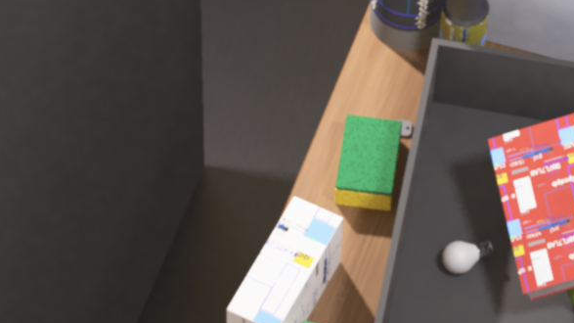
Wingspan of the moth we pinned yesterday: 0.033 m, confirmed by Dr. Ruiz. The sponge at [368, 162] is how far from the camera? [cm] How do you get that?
Physical span ≈ 10.6 cm
Opposite edges: (361, 206), (374, 117)
Span in the image = √((374 − 361)² + (206 − 117)²) = 90 px
Focal length ≈ 3000 px
Depth = focal length × physical span / span in the image = 3000 × 10.6 / 90 = 353.3 cm
